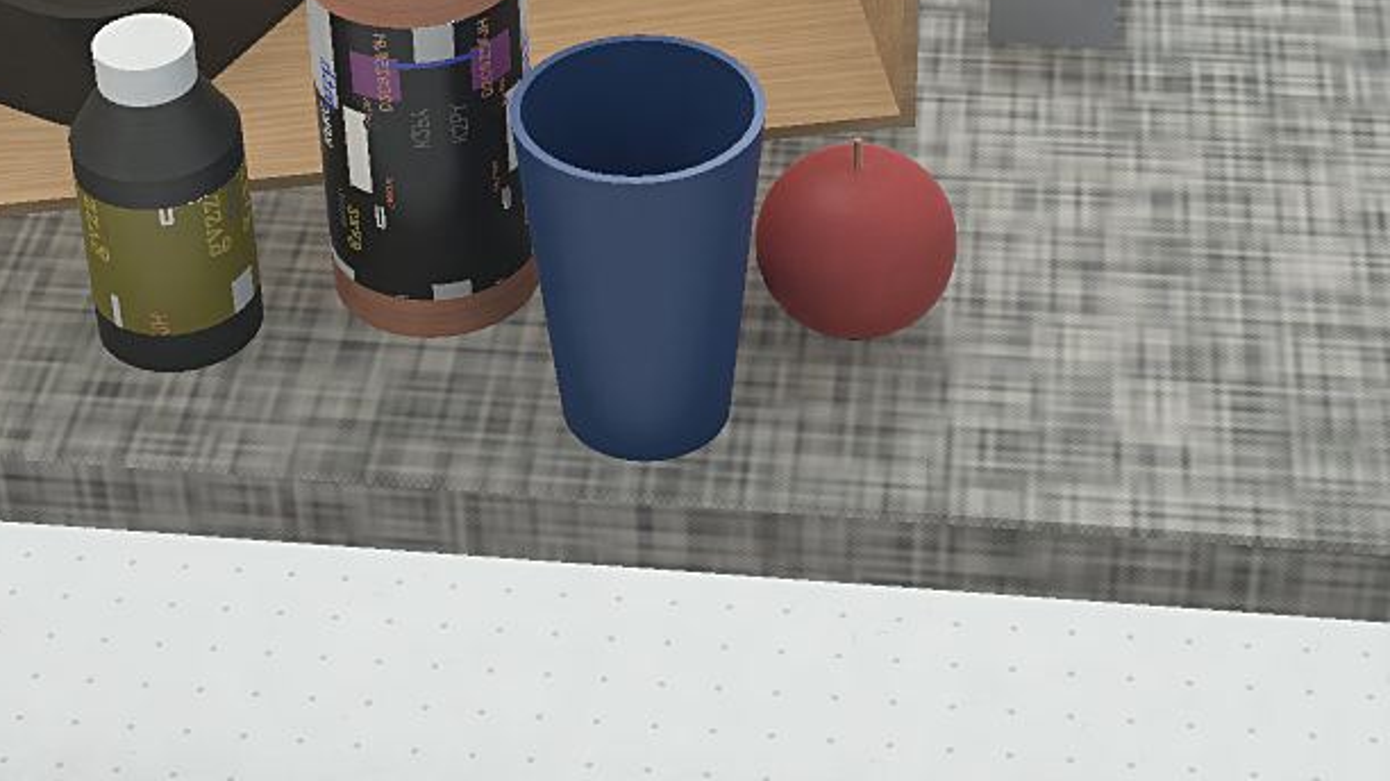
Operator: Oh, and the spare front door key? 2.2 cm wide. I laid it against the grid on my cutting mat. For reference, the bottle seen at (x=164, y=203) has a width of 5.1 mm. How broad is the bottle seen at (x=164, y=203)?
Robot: It looks closer to 5.1 cm, so I'd double-check that 5.1 mm.
